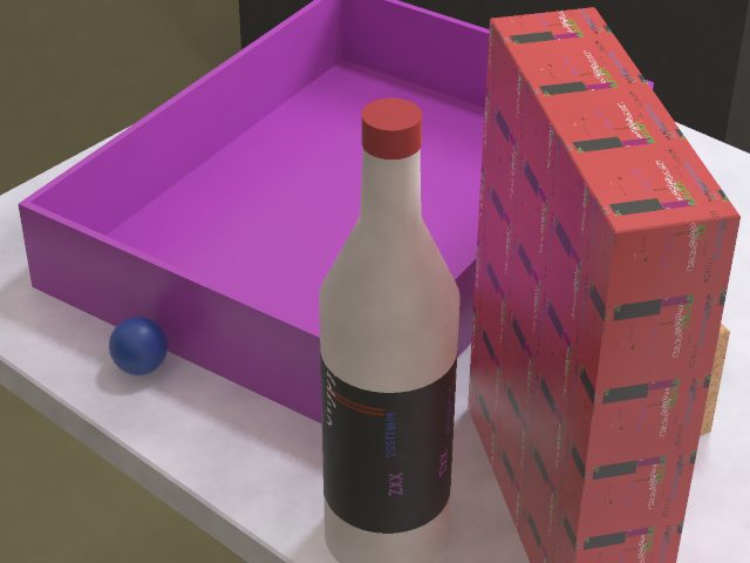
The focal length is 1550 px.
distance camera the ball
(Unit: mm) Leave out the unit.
1037
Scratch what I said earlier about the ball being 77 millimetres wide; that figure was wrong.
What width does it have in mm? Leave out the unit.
38
